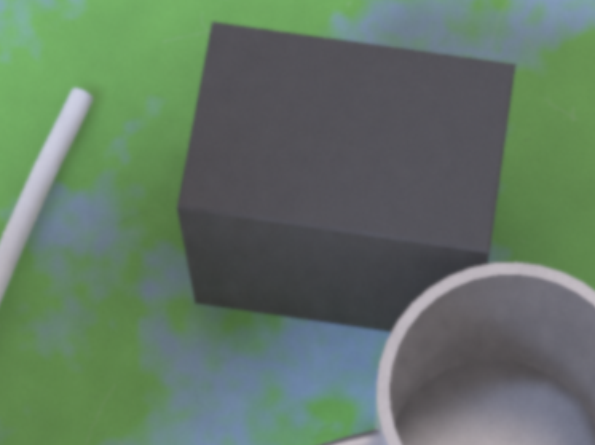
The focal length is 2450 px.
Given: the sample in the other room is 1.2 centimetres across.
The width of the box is 8 centimetres.
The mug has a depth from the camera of 68.2 centimetres.
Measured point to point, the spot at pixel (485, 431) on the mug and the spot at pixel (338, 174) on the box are 10.1 centimetres apart.
